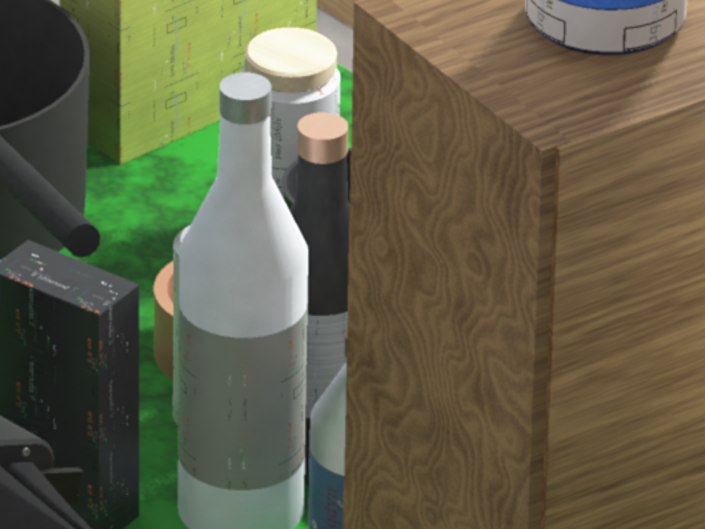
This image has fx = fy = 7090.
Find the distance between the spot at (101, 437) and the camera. 4.21m from the camera.
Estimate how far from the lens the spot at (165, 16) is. Roughly 4.58m.
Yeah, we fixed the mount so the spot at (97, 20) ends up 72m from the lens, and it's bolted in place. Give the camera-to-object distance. Roughly 4.57m. The 72m figure must have the wrong number or unit.
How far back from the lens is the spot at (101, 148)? About 4.62m from the camera.
